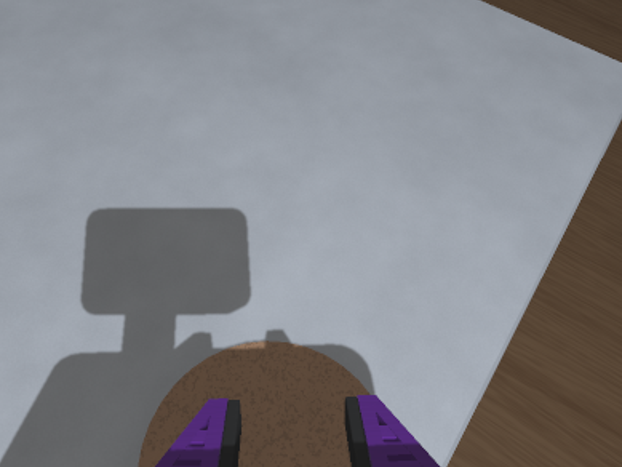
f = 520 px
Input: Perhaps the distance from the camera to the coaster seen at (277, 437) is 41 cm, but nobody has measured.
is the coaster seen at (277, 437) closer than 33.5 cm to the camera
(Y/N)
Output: Y
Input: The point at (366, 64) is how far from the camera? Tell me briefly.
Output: Looks like 31.1 cm.
